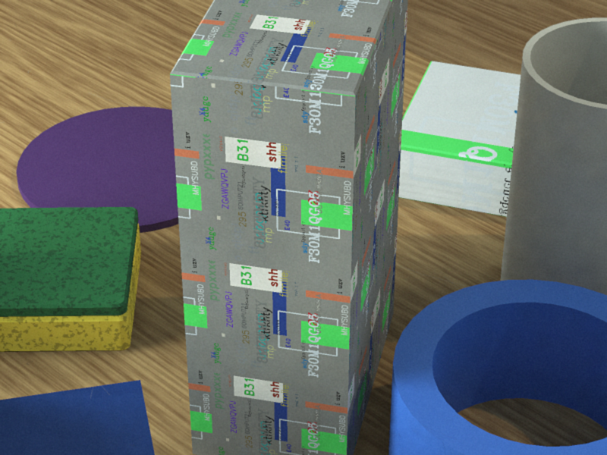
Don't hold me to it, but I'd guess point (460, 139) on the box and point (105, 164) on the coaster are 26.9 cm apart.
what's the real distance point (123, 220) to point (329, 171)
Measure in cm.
18.8 centimeters
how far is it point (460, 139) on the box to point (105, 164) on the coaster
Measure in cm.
16.8 centimeters
